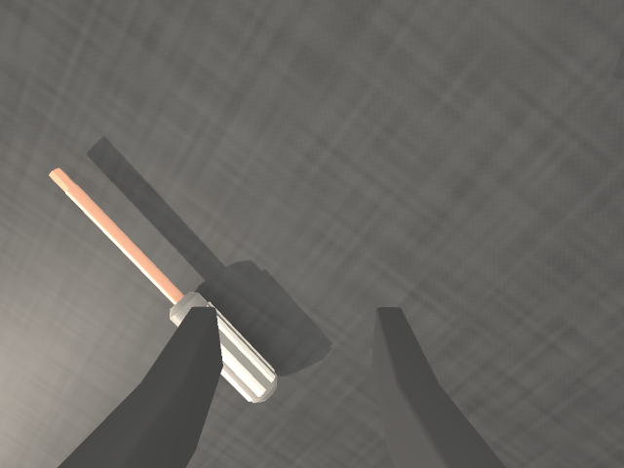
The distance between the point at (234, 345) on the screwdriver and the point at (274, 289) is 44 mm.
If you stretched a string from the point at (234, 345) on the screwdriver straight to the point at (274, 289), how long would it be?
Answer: Between the point at (234, 345) on the screwdriver and the point at (274, 289), the distance is 44 mm.
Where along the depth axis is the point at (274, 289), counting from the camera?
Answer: The range from the camera to the point at (274, 289) is 235 mm.
